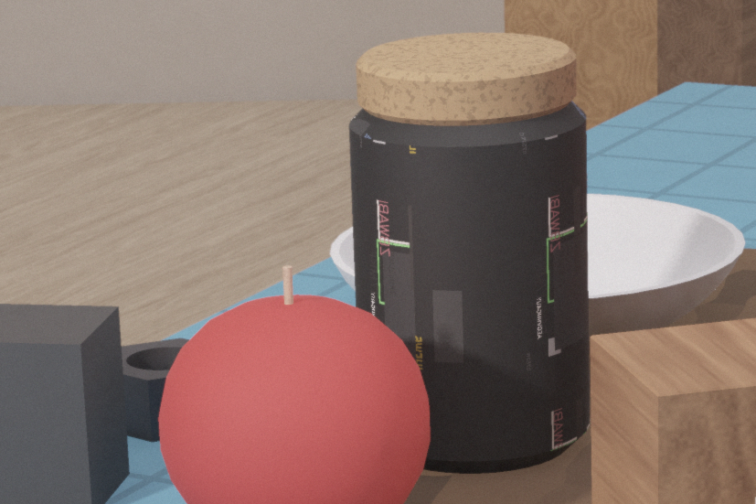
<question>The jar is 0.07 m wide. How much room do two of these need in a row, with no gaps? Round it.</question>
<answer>Going by the figure you gave, it's 0.14 m.</answer>
